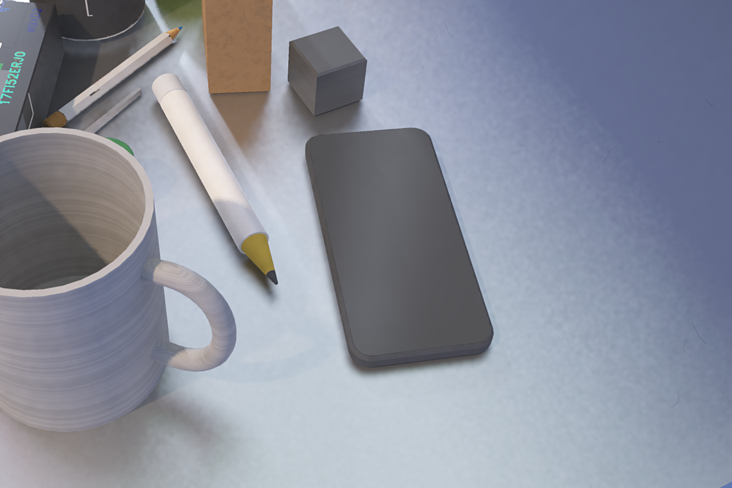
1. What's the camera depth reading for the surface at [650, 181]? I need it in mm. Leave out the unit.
559
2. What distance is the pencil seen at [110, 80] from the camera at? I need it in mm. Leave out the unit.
558
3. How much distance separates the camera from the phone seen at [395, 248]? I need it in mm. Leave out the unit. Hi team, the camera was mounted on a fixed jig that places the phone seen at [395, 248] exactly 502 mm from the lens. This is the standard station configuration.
502
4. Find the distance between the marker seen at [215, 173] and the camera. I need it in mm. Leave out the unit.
512
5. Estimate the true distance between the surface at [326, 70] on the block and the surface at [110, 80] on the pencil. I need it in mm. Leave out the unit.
121
